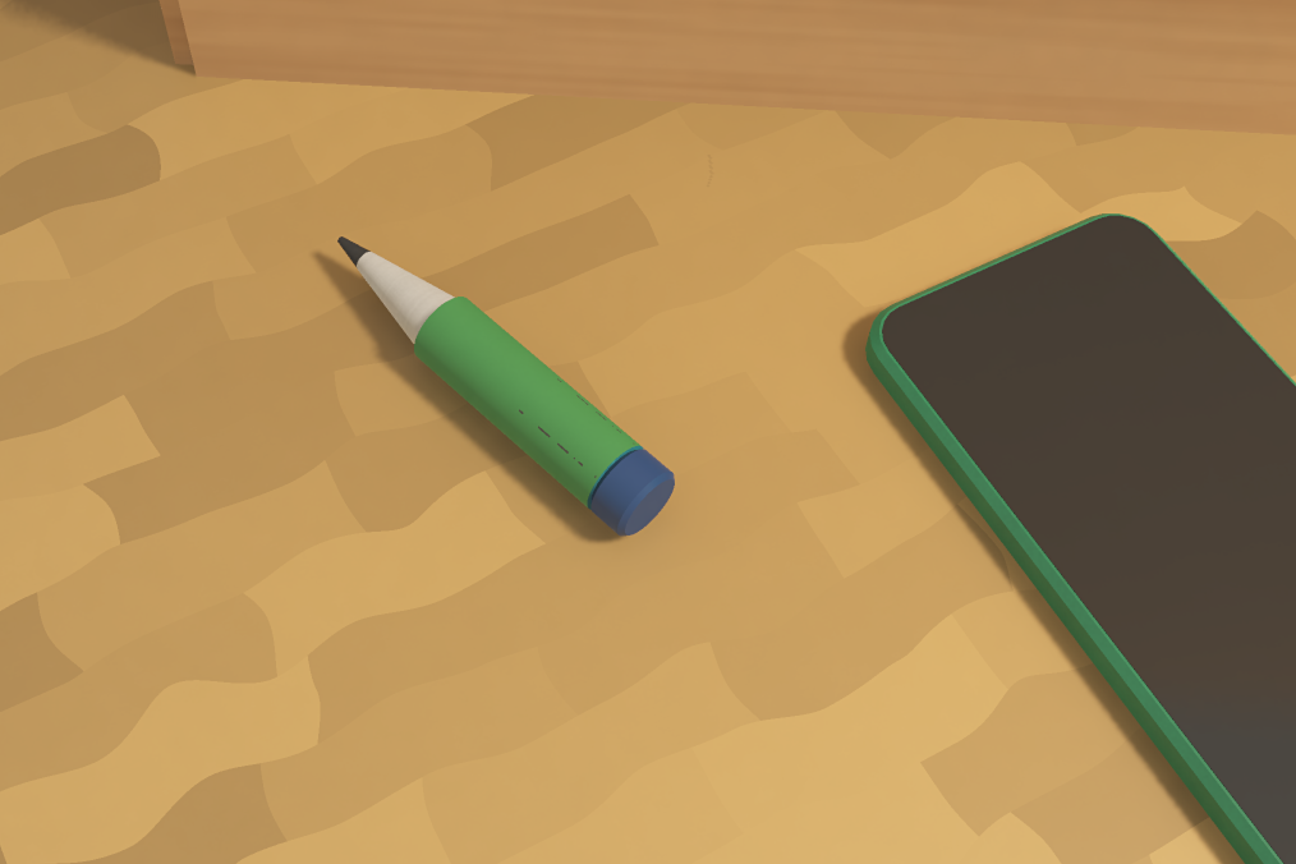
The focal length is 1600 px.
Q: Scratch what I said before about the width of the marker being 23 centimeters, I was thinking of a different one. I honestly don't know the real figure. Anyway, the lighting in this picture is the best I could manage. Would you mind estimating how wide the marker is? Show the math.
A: Depth ≈ 30.0 cm
Opposite edges: (473, 404), (524, 346)
Size in the image = √((524 - 473)² + (404 - 346)²) = 77 px
Physical size = depth · size in the image / focal length = 30.0 · 77 / 1600 = 1.4 cm
